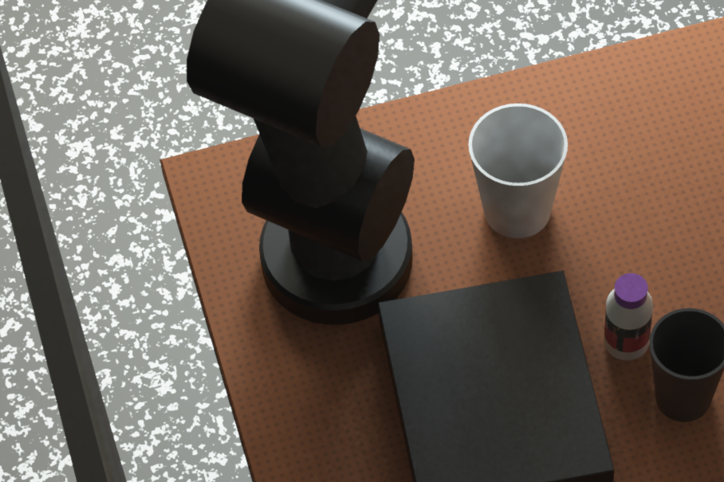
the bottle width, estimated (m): 0.04
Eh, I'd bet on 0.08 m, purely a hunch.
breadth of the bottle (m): 0.04
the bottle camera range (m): 2.28
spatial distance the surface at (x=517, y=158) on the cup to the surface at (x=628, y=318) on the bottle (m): 0.22
